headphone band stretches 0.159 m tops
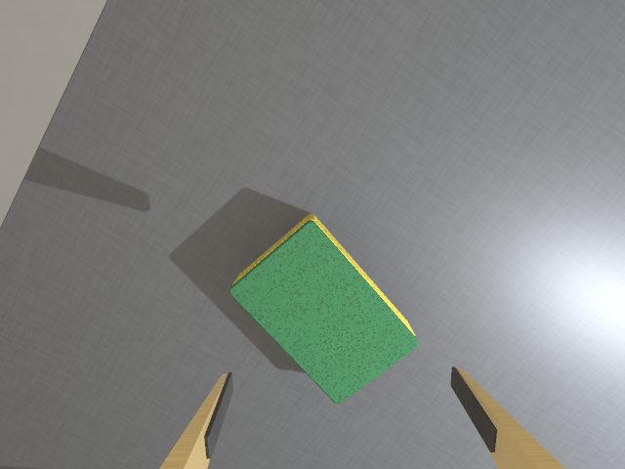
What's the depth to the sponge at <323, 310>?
approximately 0.219 m
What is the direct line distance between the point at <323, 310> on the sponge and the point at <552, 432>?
approximately 0.205 m
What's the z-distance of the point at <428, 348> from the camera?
approximately 0.255 m
